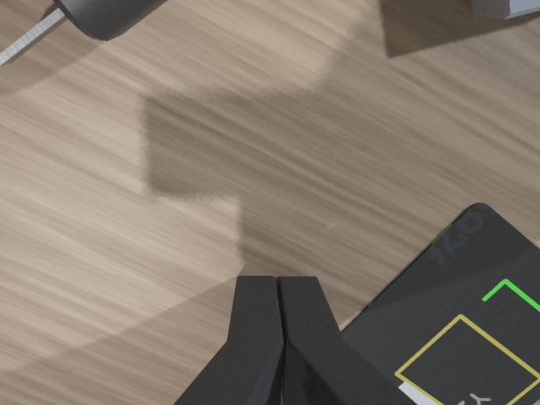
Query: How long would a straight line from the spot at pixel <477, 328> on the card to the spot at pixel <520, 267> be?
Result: I get 0.018 m.
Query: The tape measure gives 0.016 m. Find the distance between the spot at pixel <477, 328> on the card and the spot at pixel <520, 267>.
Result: 0.016 m
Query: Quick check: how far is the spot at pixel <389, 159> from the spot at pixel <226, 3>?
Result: I get 0.041 m.
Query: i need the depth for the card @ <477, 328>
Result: It's 0.118 m away.
